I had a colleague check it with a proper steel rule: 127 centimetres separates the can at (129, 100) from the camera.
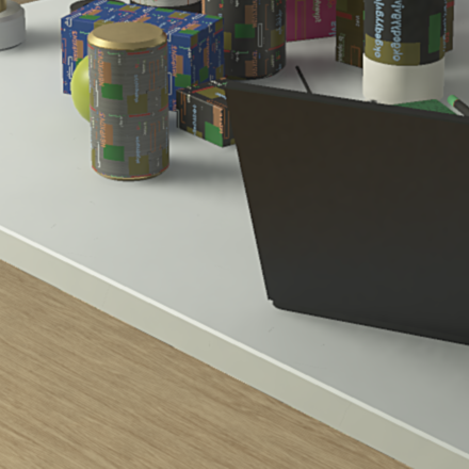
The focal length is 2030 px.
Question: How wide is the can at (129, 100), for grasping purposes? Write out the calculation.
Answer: Distance from the camera = 127.0 cm (from the question)
Edge pixels: (89, 102), (167, 100)
Span in the image = √((167 - 89)² + (102 - 100)²) = 78 px
True span = distance from the camera · span in the image / focal length = 127.0 · 78 / 2030 = 4.9 cm
